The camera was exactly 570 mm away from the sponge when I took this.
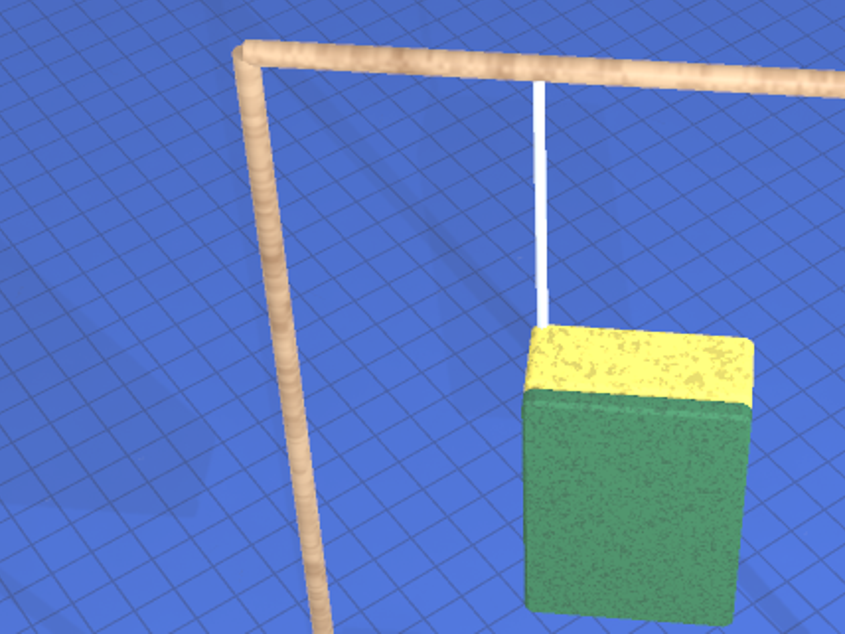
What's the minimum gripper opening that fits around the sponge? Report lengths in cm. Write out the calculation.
Depth ≈ 57.0 cm (given)
Edges: (523, 468), (744, 482)
Size in the image = √((744 - 523)² + (482 - 468)²) = 221 px
Focal length ≈ 2190 px
Physical size = depth · size in the image / focal length = 57.0 · 221 / 2190 = 5.8 cm
